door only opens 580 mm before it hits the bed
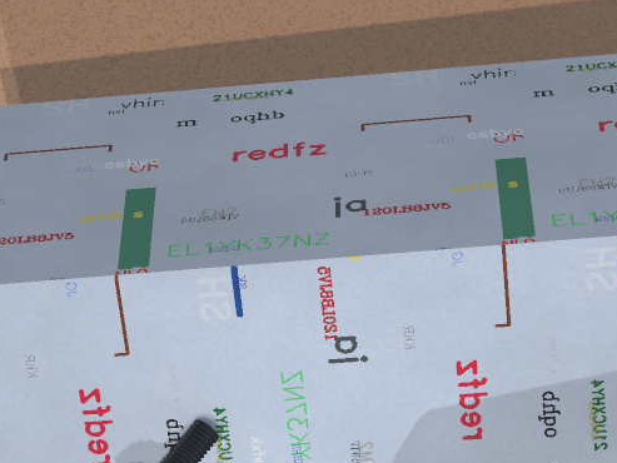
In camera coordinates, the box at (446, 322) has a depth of 538 mm.
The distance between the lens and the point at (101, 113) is 587 mm.
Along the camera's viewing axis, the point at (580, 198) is 541 mm out.
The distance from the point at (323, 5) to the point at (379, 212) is 146 mm.
